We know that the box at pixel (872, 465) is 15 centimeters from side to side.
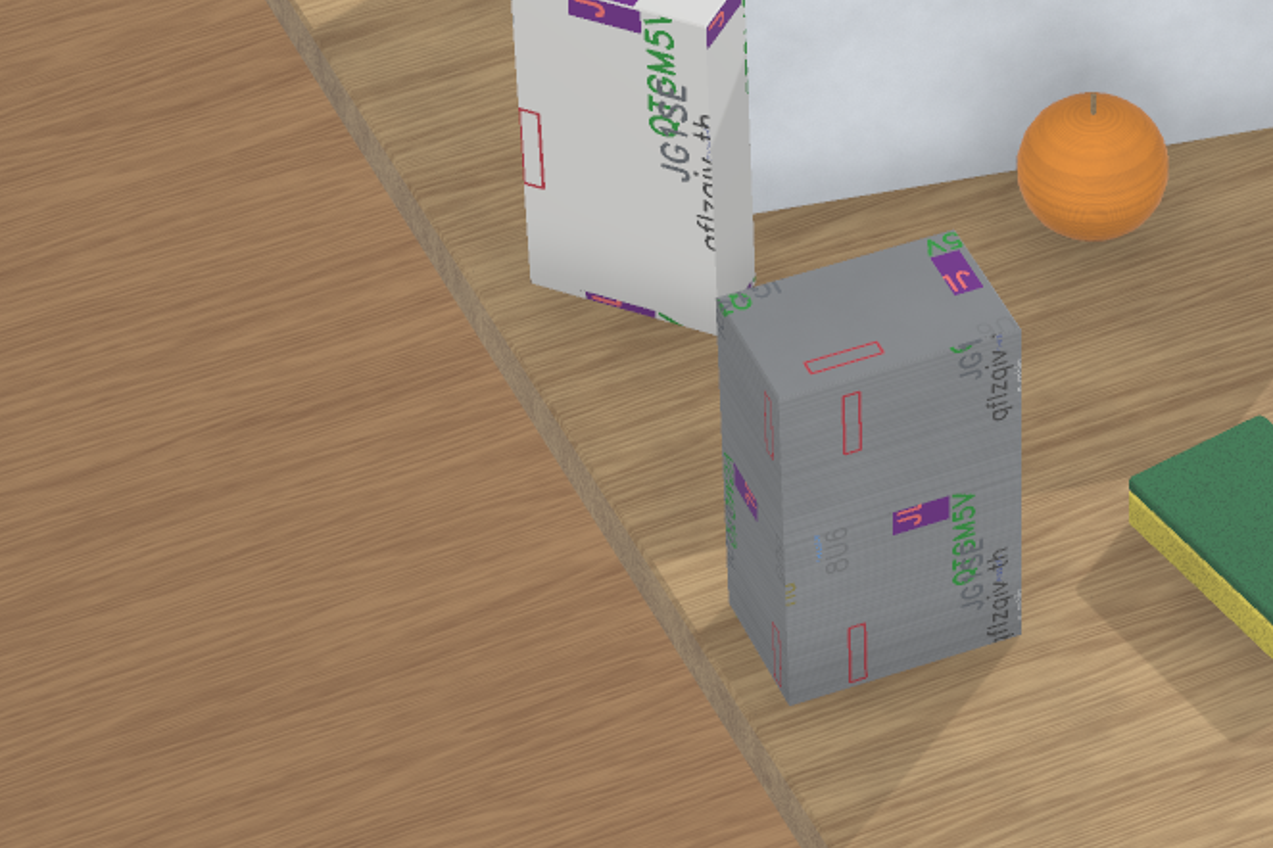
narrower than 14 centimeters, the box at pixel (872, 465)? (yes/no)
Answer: No
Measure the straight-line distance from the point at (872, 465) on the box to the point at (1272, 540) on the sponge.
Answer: Around 25 centimeters
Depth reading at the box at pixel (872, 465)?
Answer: Around 306 centimeters
